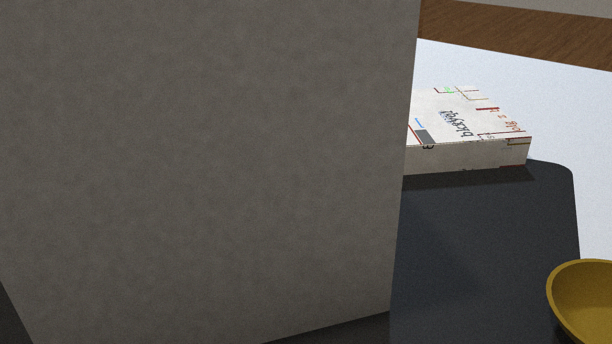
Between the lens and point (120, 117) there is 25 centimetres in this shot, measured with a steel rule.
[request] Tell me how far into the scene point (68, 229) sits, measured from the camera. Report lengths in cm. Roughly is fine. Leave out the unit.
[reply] 28
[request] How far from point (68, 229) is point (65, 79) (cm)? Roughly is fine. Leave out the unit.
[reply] 10
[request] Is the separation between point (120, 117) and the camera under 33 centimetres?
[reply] Yes.
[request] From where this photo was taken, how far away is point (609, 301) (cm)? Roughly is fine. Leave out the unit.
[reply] 40
